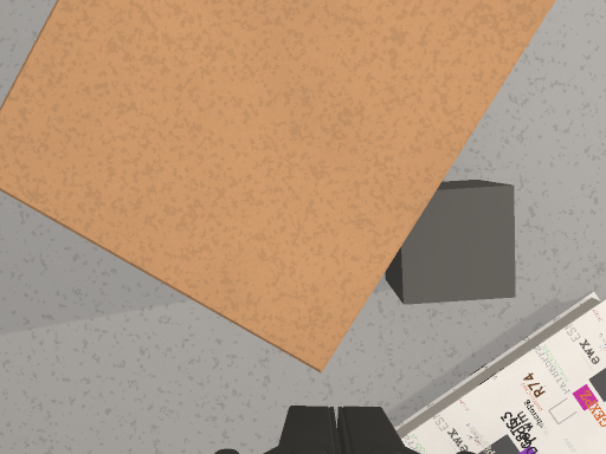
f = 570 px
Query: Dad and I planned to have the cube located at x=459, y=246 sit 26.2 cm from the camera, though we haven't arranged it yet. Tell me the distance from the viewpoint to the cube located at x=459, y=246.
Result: 18.8 cm
